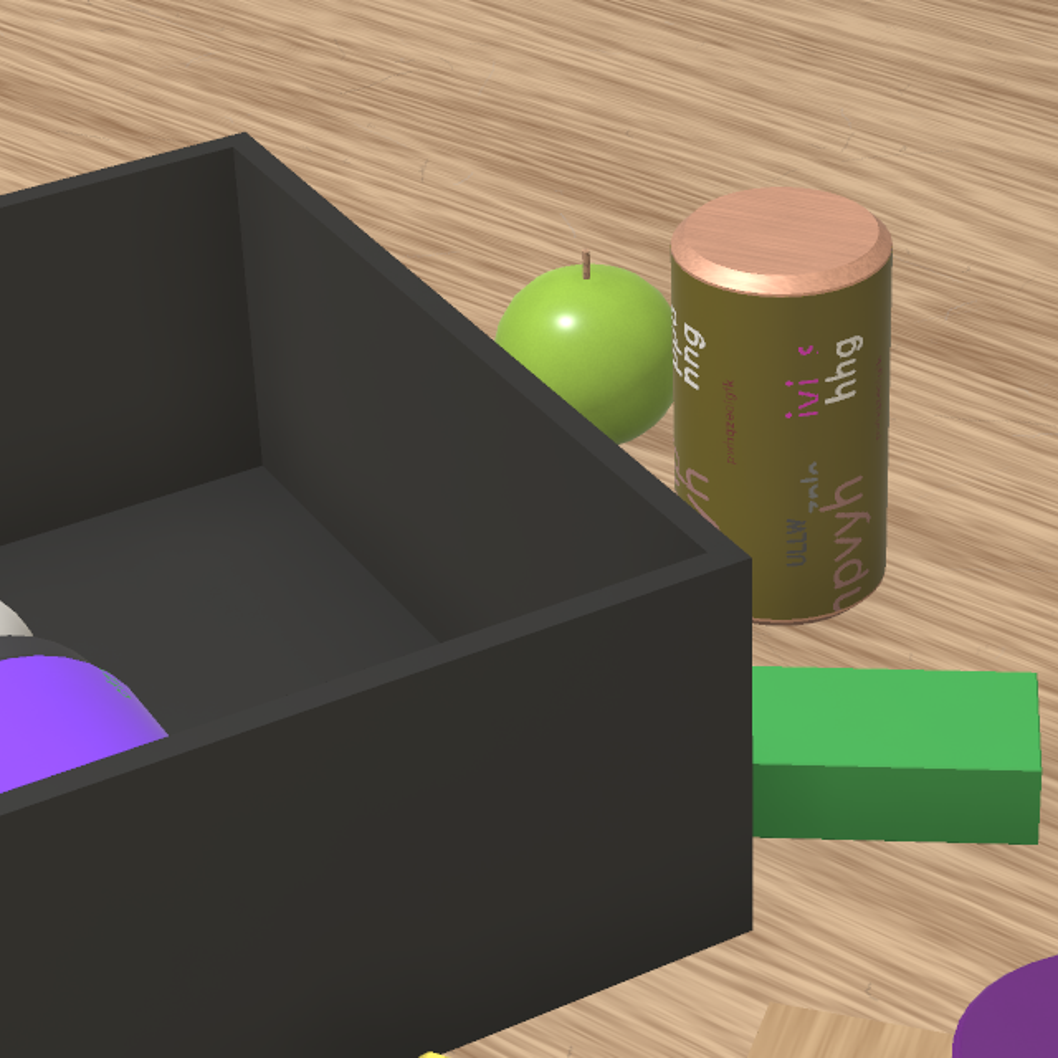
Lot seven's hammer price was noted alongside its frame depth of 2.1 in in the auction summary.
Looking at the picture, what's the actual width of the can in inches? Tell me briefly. roughly 2.5 in
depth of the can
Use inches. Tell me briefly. Its depth is about 39.4 in.
